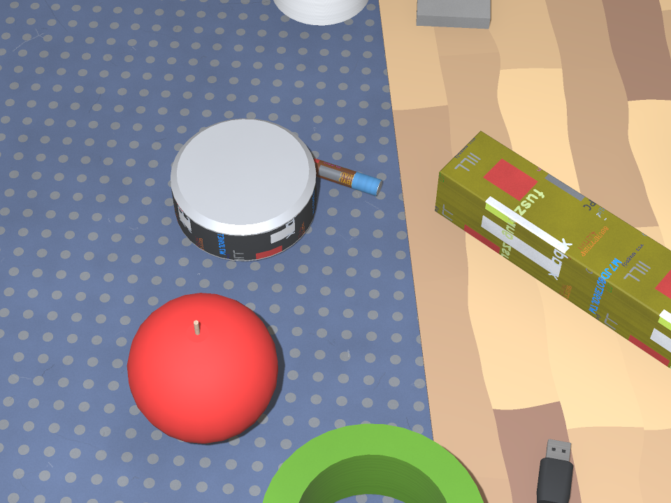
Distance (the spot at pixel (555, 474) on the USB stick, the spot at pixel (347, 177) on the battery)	22.1cm.
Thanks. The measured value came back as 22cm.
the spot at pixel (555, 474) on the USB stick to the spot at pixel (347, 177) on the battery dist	22cm.
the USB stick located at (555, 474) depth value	71cm.
